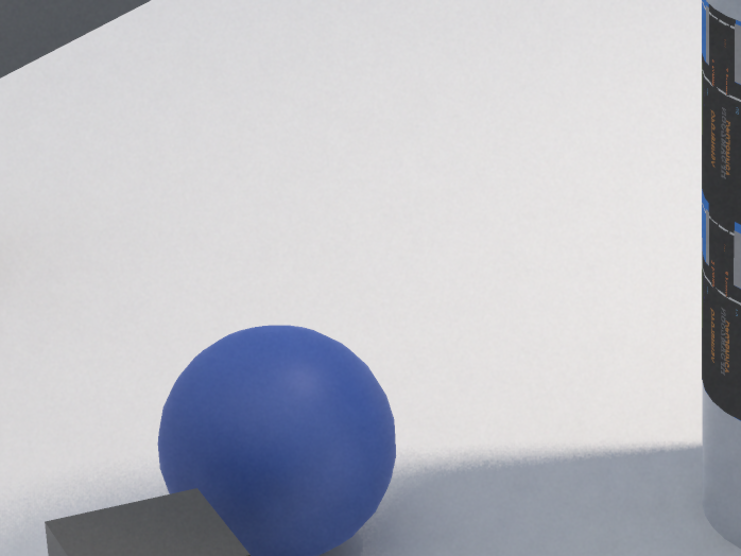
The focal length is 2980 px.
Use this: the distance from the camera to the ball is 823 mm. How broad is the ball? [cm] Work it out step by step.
Distance from the camera = 82.3 cm (from the question)
Endpoints: (189, 364), (373, 514)
Apparent size = √((373 − 189)² + (514 − 364)²) = 237 px
Physical size = distance from the camera × apparent size ÷ focal length = 82.3 × 237 ÷ 2980 = 6.5 cm
